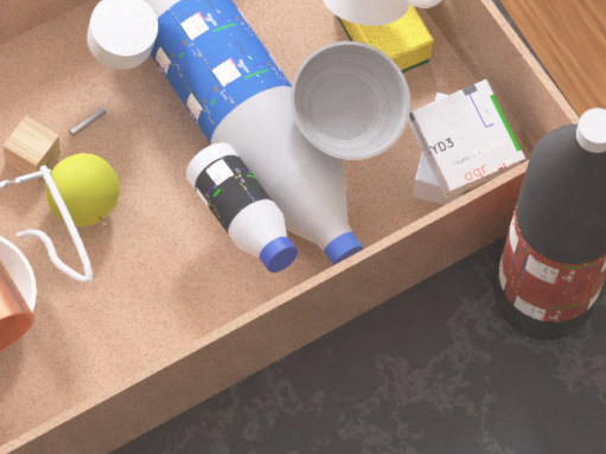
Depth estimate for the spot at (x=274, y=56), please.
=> About 2.33 m.
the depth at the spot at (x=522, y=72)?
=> About 2.23 m.
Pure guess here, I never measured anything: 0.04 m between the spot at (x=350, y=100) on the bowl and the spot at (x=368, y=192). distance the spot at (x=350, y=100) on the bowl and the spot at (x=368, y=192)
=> About 0.1 m.
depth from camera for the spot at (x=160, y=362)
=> About 2.07 m.
